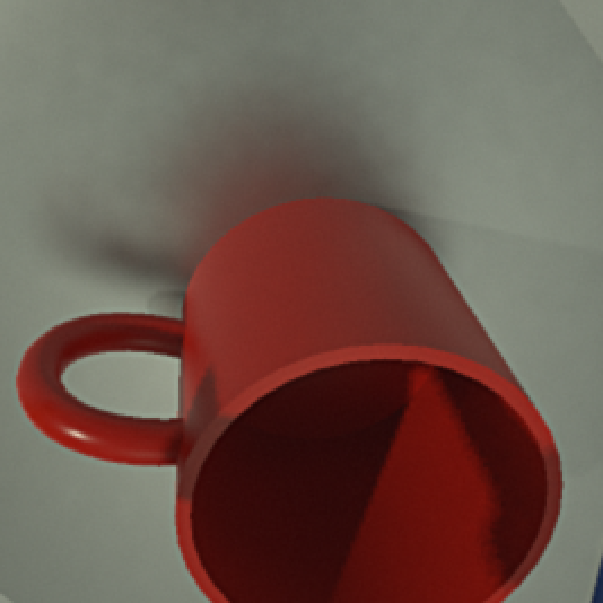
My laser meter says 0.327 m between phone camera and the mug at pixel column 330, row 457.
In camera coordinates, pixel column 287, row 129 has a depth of 0.286 m.
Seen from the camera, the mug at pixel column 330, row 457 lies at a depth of 0.327 m.
